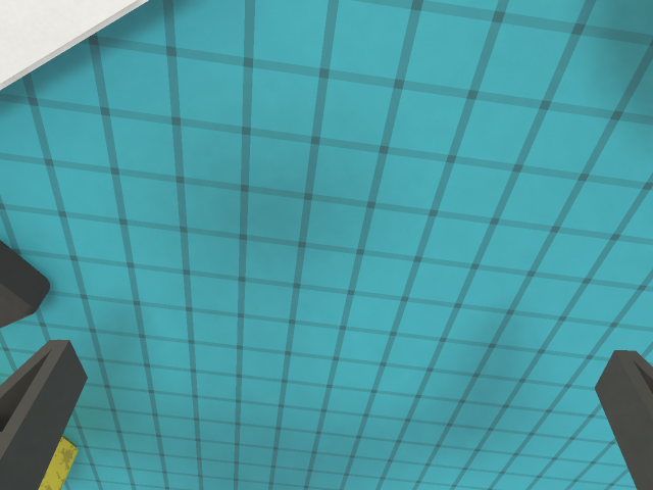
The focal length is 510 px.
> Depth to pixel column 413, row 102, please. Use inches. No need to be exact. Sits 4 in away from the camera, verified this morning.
4 in
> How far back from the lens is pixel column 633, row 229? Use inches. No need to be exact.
about 5 in
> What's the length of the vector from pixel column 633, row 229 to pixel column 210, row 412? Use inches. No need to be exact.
about 6 in
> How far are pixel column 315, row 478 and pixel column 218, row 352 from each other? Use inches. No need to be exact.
about 3 in
